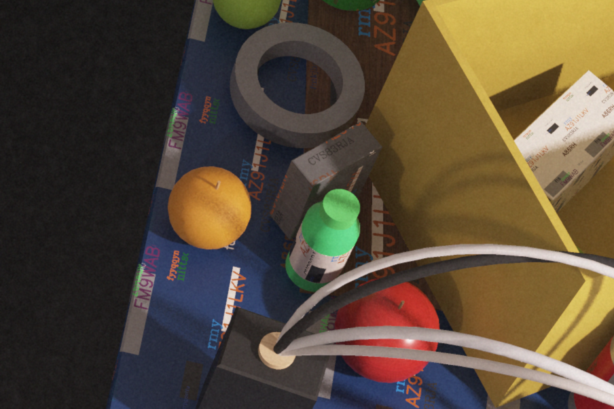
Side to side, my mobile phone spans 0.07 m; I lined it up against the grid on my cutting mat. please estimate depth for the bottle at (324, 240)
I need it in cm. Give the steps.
Physical span ≈ 4.6 cm
Endpoints: (299, 227), (350, 252)
Apparent span = √((350 - 299)² + (252 - 227)²) = 57 px
Focal length ≈ 2030 px
Distance = focal length × physical span / apparent span = 2030 × 4.6 / 57 = 163.8 cm
